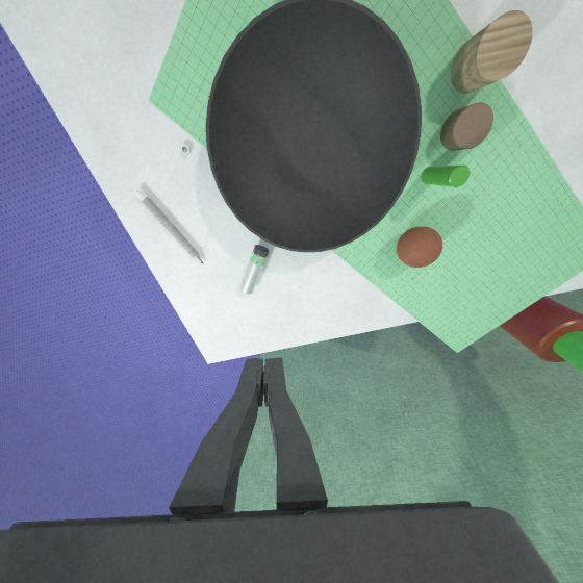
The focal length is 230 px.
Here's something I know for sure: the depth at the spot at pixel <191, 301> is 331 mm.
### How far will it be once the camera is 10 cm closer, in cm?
23.1 cm.

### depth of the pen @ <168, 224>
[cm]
27 cm.

